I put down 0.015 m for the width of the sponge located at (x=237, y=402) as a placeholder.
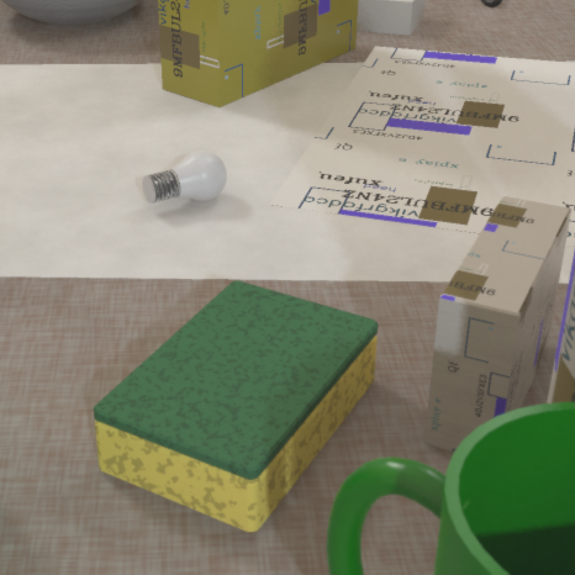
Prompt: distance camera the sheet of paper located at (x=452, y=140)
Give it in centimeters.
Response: 68.9

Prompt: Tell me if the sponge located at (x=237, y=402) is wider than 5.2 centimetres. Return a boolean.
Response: True

